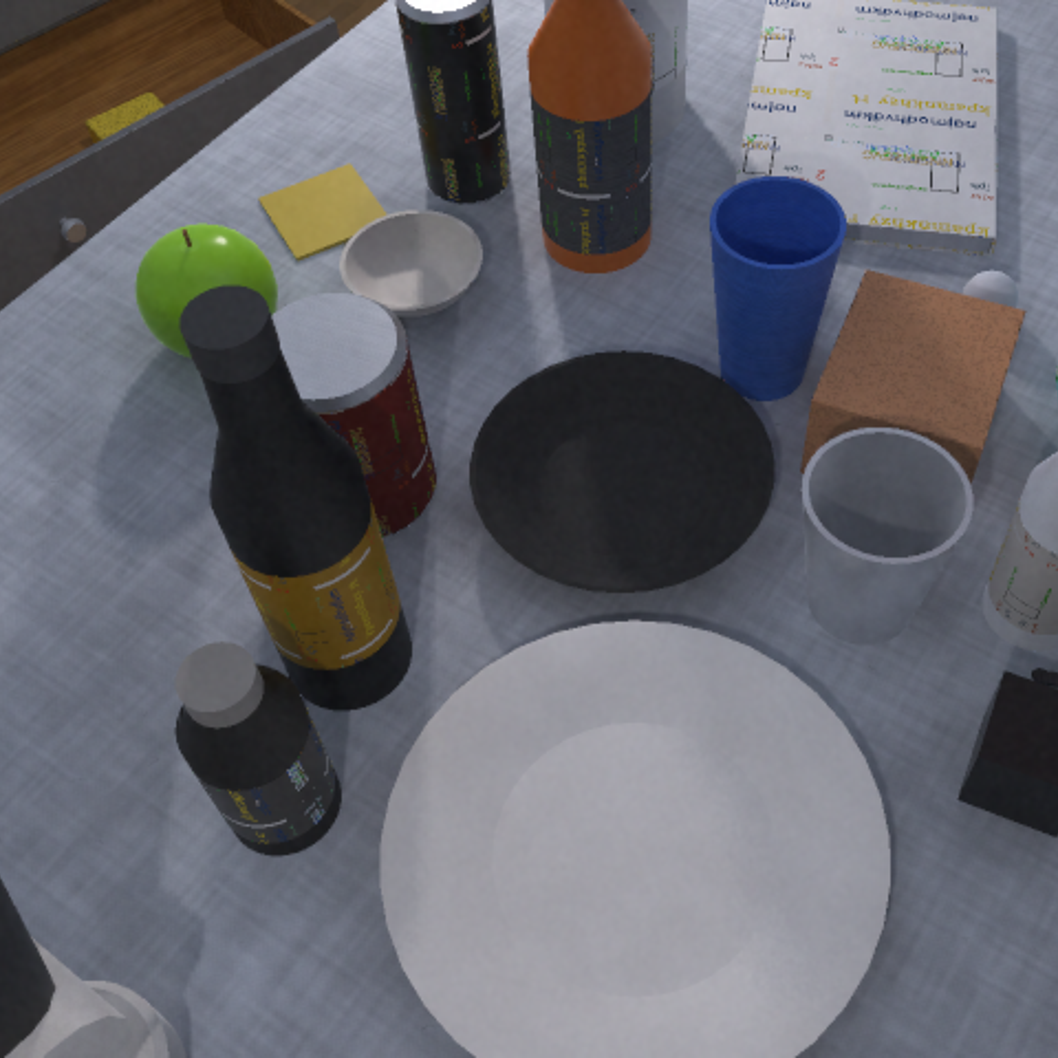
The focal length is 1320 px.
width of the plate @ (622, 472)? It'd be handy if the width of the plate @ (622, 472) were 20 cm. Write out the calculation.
Depth ~ 66.7 cm
Opposite edges: (470, 471), (772, 471)
Size in pixels = 772 - 470 = 302 px
Real size = depth * size in pixels / focal length = 66.7 * 302 / 1320 = 15.3 cm
